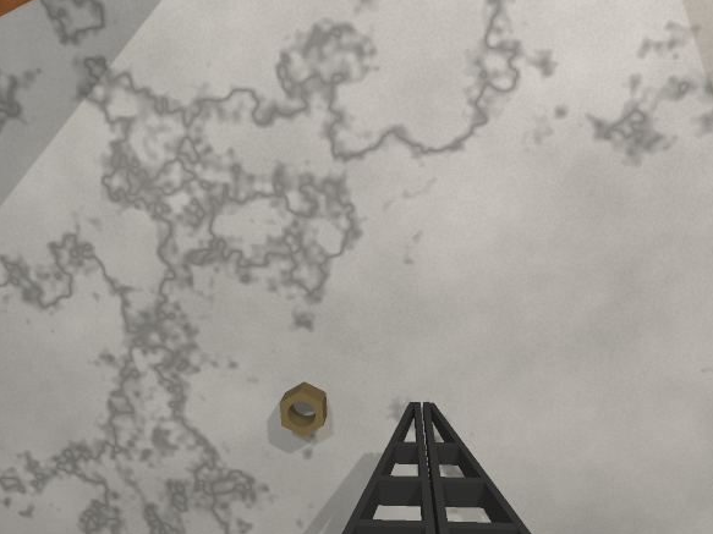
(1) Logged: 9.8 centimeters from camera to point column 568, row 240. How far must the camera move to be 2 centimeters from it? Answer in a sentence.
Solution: That would be 7.8 centimeters.
